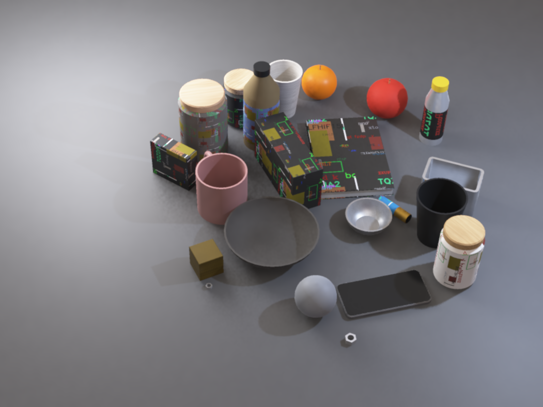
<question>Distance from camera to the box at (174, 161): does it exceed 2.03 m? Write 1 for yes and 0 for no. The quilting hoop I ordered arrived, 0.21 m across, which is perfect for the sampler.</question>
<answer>0</answer>
